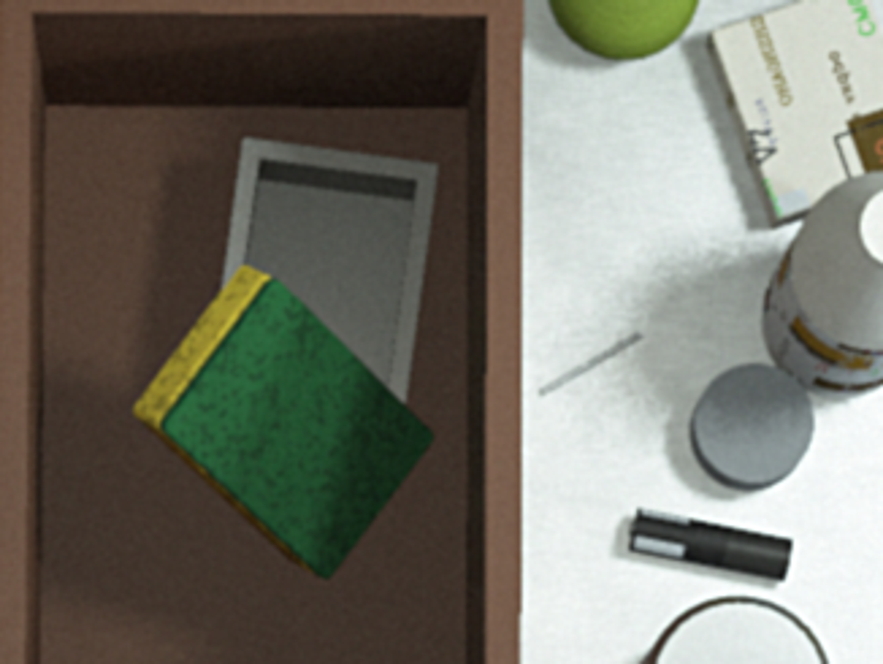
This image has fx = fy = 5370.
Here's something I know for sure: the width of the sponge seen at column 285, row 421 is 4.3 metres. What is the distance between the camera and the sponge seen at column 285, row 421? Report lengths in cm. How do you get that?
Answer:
4.3 metres can't be right, so I'll go by the picture.
Real size: about 7.6 cm
Edge pixels: (220, 492), (351, 351)
Size in pixels = sqrt((351 - 220)^2 + (492 - 351)^2) = 192 px
Distance = focal length * real size / size in pixels = 5370 * 7.6 / 192 = 212.6 cm
